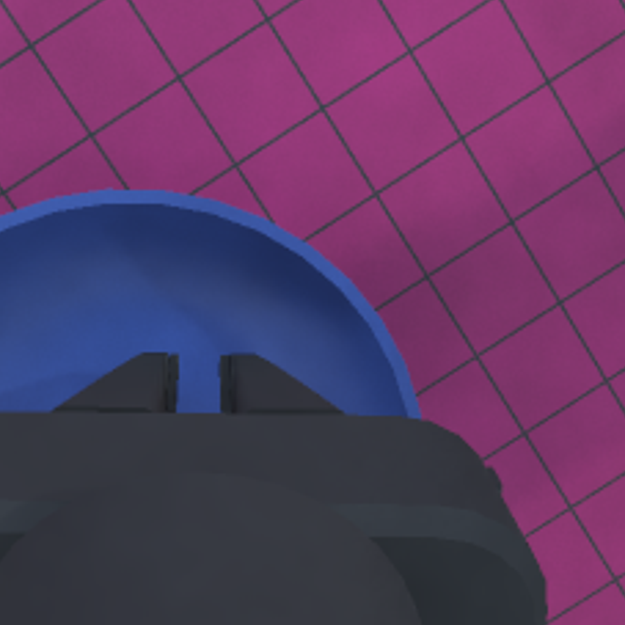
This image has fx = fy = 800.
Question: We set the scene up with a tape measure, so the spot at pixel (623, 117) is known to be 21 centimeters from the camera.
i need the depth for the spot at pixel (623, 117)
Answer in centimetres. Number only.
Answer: 21

